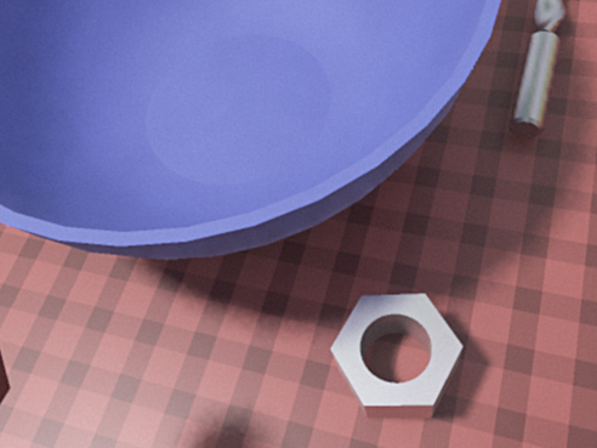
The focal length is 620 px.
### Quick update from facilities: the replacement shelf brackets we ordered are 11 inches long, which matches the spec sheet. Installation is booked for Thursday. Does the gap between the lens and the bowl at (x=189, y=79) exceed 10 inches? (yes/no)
no

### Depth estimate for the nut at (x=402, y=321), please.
6 inches

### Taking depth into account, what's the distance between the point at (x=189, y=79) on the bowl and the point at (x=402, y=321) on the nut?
4 inches

